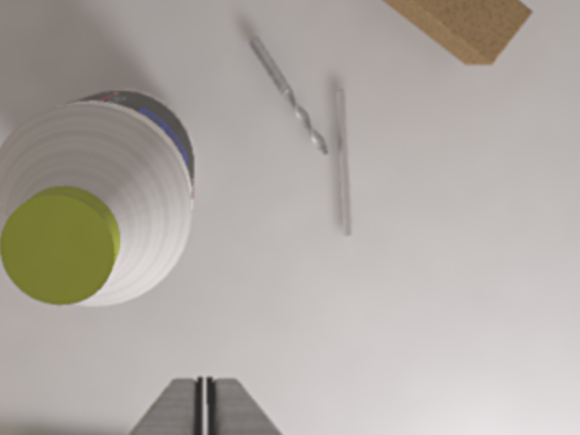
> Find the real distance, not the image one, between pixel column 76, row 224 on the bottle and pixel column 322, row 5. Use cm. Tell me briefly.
My estimate is 19.8 cm.
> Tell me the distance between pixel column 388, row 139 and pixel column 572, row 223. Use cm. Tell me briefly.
It's about 10.9 cm.
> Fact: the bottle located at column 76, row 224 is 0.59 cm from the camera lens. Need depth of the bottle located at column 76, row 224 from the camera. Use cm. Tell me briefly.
That 0.59 cm doesn't fit this picture. I'd estimate 16.3 cm.
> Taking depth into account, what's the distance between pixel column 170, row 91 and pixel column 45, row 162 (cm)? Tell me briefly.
I'd say 13.9 cm.
